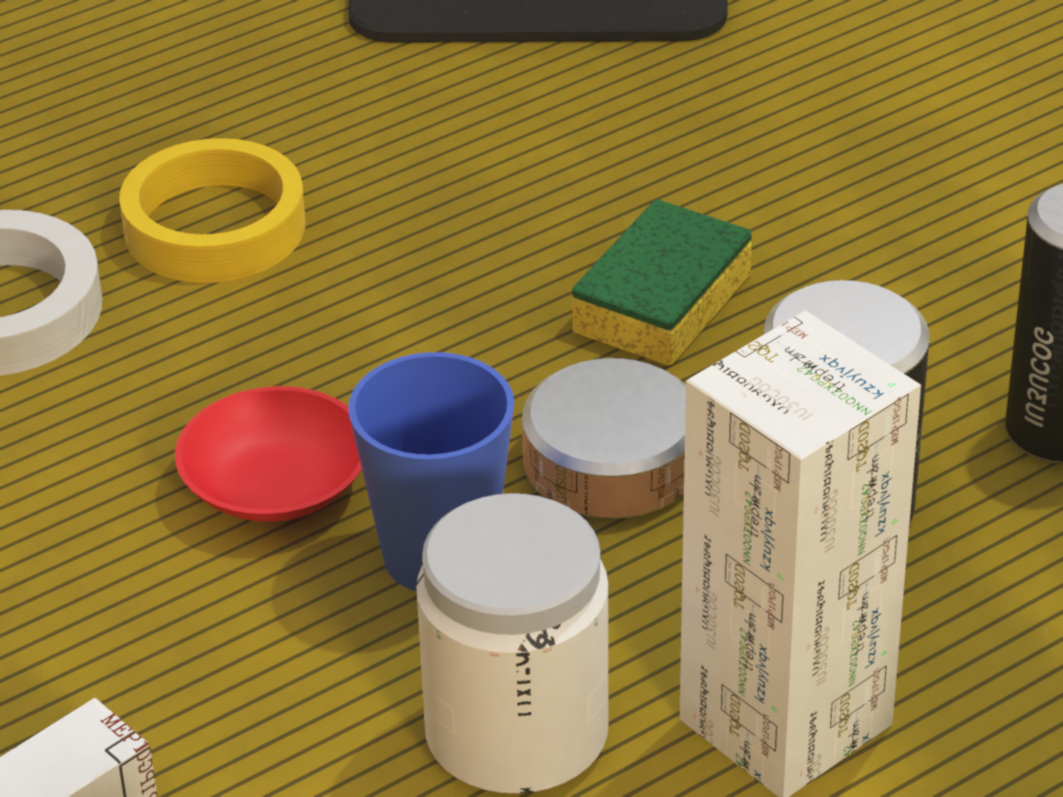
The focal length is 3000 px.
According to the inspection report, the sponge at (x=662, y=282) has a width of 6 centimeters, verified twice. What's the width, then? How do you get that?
Real size ≈ 6.0 cm (from the question)
Answer: 6.0 cm
